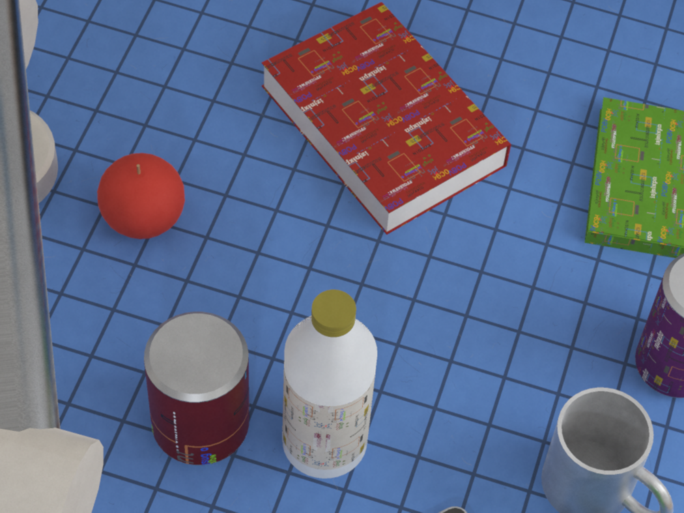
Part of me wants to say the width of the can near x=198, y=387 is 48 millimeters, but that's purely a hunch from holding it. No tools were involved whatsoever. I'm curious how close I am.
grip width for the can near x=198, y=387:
71 millimeters
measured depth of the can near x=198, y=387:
1215 millimeters
